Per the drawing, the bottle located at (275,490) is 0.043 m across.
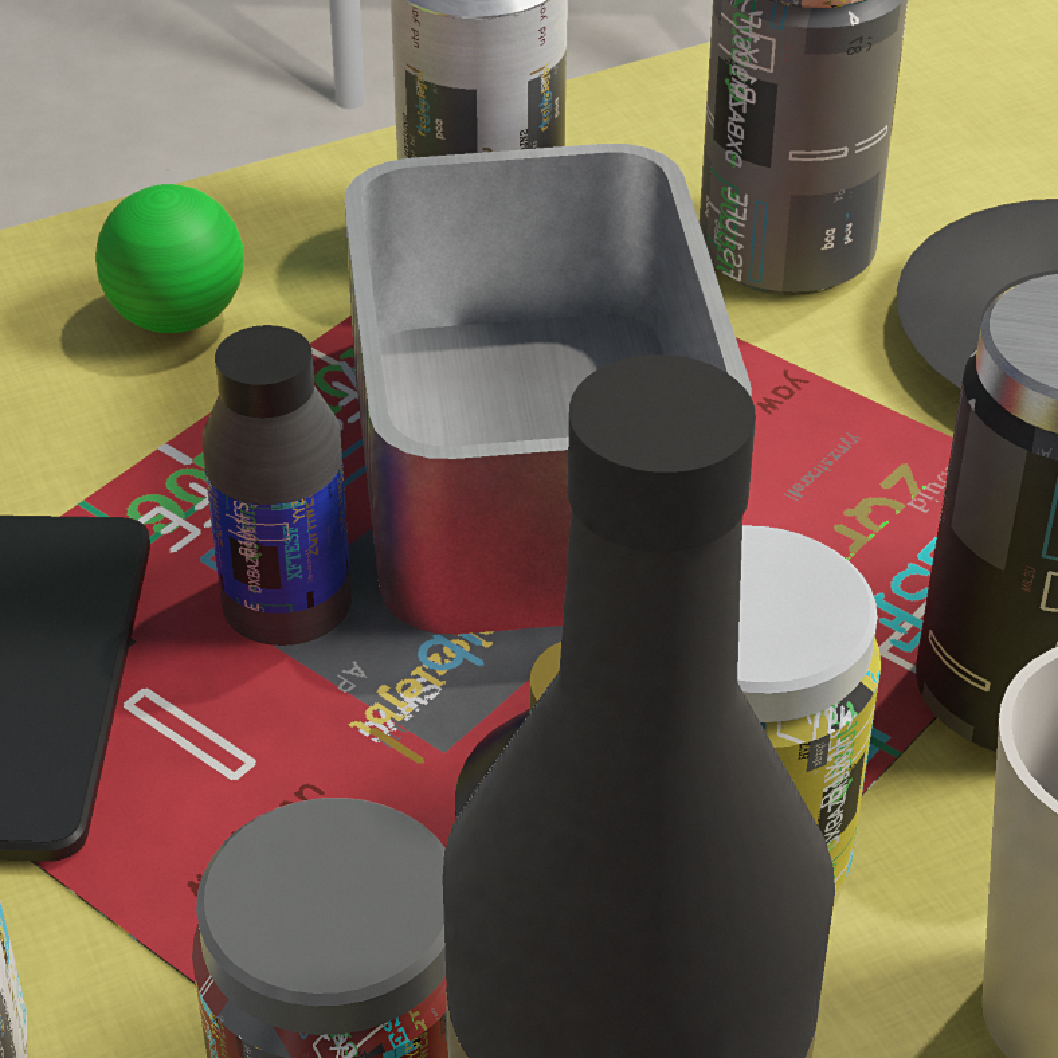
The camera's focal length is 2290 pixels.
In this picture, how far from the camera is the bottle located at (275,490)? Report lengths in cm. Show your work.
True span ≈ 4.3 cm (from the question)
Edges: (208, 492), (343, 477)
Span in the image = sqrt((343 - 208)^2 + (492 - 477)^2) = 136 px
Distance = focal length * true span / span in the image = 2290 * 4.3 / 136 = 72.4 cm
